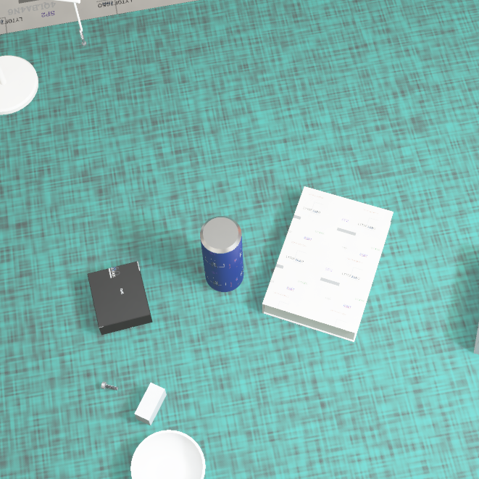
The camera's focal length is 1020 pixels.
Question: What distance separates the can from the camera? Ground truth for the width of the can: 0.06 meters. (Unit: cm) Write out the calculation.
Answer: Physical size = 6.0 cm (as stated)
Opposite edges: (202, 255), (242, 252)
Size in pixels = √((242 - 202)² + (255 - 252)²) = 40 px
Distance = focal length × physical size / size in pixels = 1020 × 6.0 / 40 = 153.0 cm
